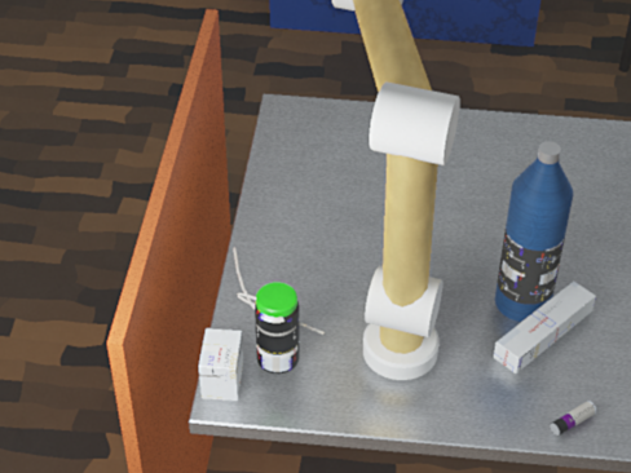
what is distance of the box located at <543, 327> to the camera around 1.9 m
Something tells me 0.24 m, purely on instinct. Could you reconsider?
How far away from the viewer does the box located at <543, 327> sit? around 1.9 m
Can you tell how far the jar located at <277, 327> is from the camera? around 1.8 m
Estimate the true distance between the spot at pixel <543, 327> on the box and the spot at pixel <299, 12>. around 1.89 m
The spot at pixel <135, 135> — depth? around 3.3 m
